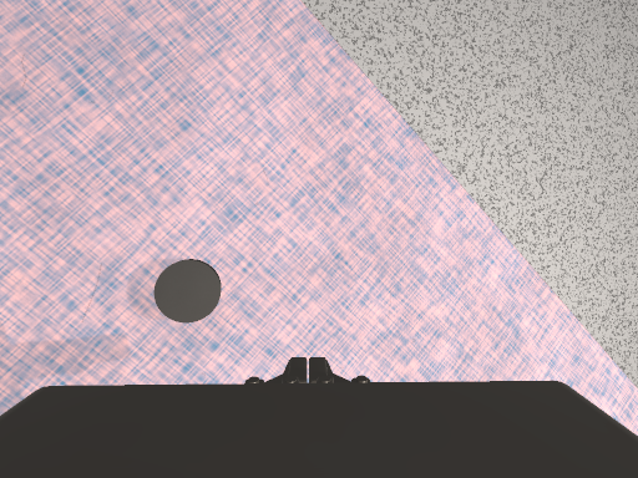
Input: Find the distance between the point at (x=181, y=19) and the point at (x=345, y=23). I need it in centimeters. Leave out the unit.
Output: 96.3
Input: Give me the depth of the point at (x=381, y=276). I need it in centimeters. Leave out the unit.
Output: 25.4
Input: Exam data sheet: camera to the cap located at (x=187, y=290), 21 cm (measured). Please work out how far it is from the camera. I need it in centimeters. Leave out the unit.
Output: 21
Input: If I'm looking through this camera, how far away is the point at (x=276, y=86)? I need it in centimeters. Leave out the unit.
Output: 24
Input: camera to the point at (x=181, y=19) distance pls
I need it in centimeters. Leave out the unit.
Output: 22.4
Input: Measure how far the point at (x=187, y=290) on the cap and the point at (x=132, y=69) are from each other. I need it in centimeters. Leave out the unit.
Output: 14.5
